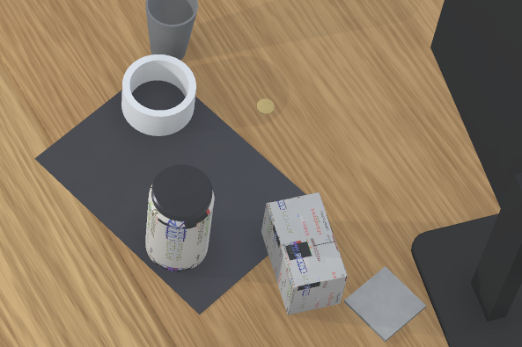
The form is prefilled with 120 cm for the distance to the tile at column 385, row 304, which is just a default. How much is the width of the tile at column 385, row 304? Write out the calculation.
Depth: about 231.2 cm
Opposite edges: (364, 283), (405, 324)
Apparent size = sqrt((405 - 364)^2 + (324 - 283)^2) = 58 px
Focal length: about 1890 px
Physical size = depth * apparent size / focal length = 231.2 * 58 / 1890 = 7.1 cm
